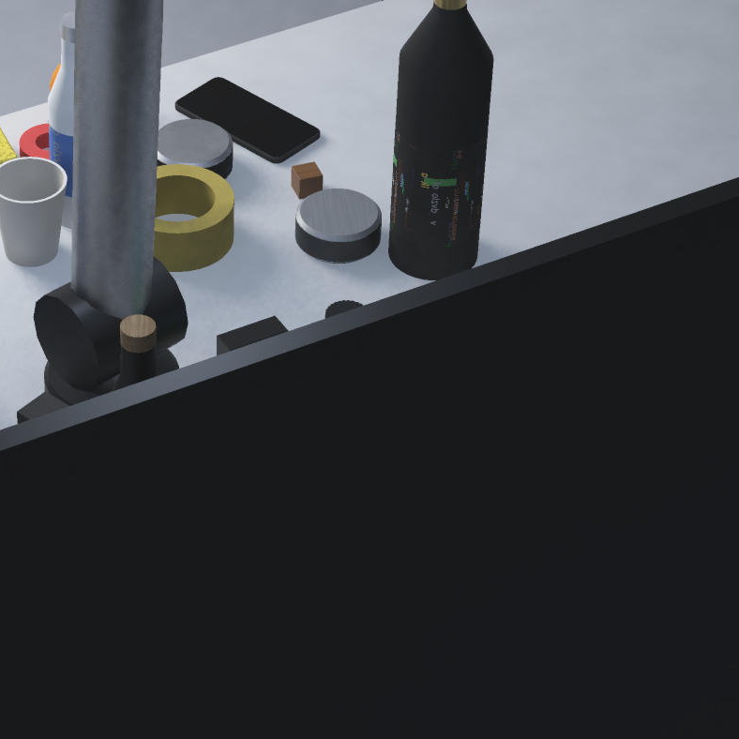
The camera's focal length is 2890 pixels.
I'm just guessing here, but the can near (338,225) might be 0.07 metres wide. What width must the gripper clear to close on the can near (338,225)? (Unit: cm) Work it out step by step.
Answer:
Depth ≈ 283.7 cm
Edge pixels: (295, 226), (381, 226)
Apparent span = 381 − 295 = 86 px
Real span = depth × apparent span / focal length = 283.7 × 86 / 2890 = 8.4 cm
